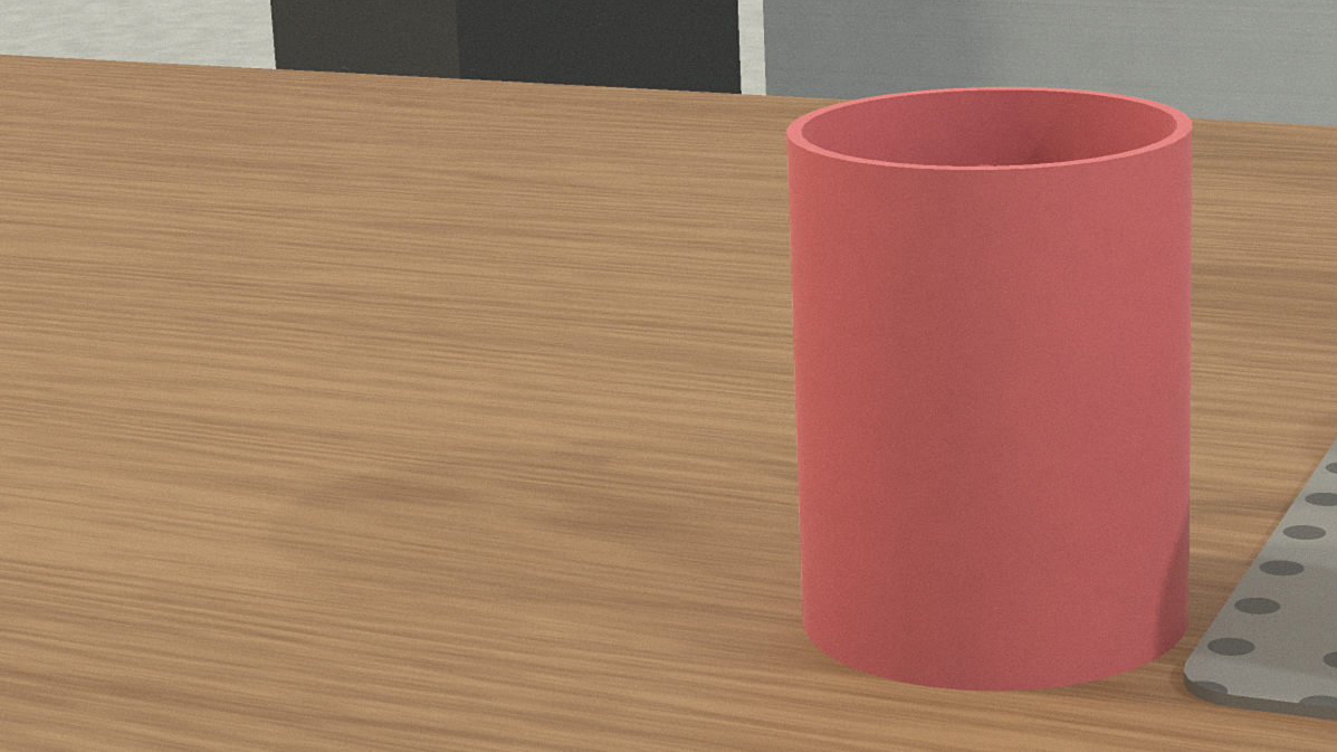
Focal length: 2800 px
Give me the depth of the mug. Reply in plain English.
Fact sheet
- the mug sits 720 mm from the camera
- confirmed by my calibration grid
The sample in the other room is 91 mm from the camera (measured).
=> The camera sees the mug at a depth of 720 mm.
